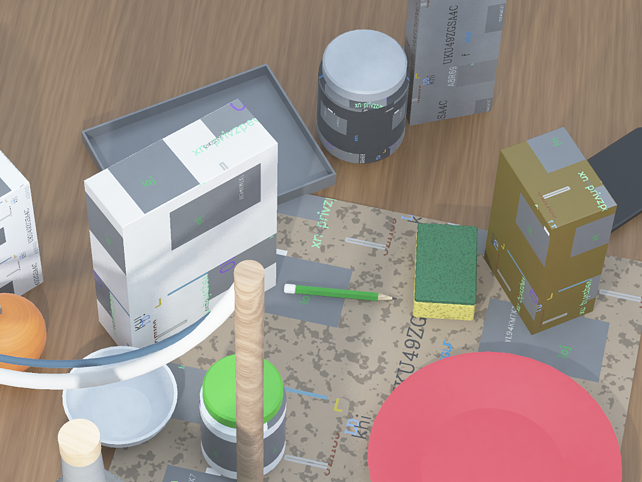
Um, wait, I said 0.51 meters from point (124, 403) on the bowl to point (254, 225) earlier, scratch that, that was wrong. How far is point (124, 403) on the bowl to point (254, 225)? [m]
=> about 0.2 meters
